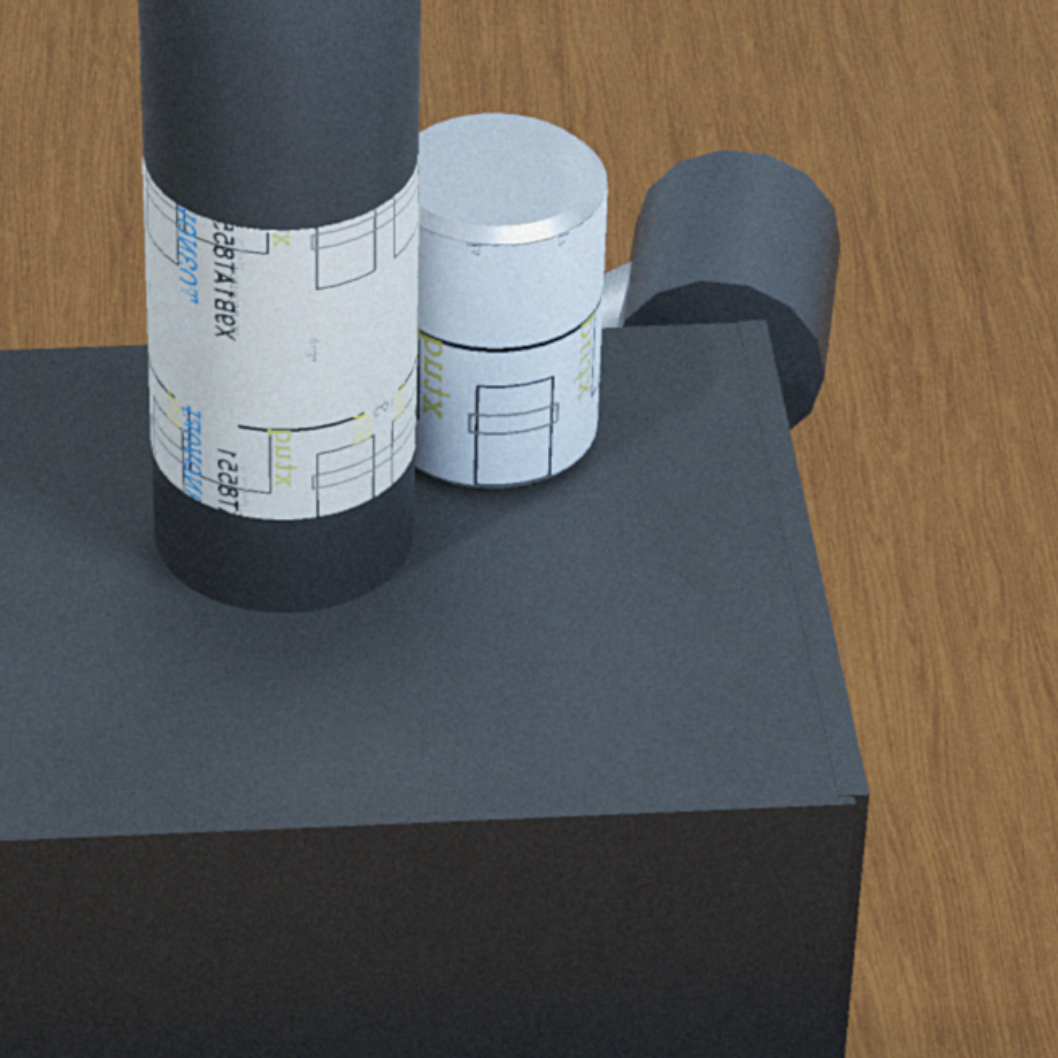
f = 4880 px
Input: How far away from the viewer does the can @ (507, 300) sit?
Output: 5.3 feet
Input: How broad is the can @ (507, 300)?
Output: 0.2 feet
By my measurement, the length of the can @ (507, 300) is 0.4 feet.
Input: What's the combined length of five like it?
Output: 2 feet
